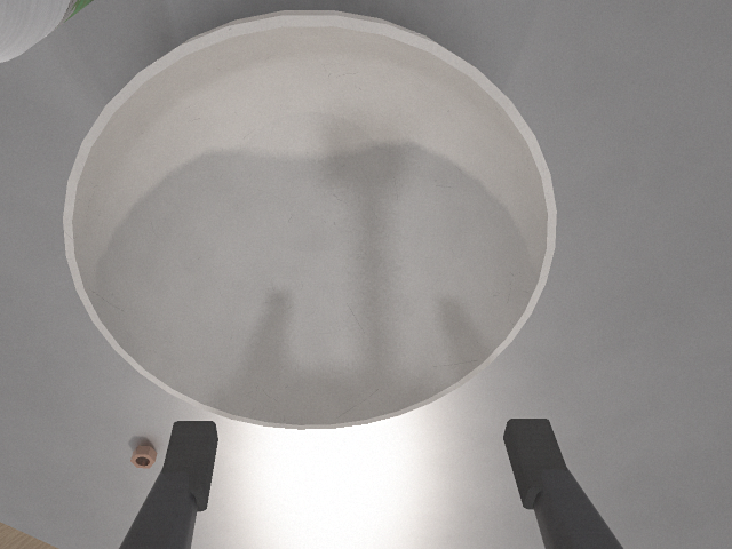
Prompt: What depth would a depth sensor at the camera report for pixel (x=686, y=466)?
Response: Pixel (x=686, y=466) sits about 41.3 centimeters away.

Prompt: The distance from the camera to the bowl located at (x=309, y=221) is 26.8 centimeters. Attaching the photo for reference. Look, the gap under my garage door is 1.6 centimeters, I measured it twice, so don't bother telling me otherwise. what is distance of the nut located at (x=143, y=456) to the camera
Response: 34.7 centimeters from the camera.

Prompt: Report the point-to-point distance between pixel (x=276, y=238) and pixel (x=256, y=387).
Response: It comes to 6.6 centimeters.

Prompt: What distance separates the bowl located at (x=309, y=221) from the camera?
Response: According to the information above, 26.8 centimeters.

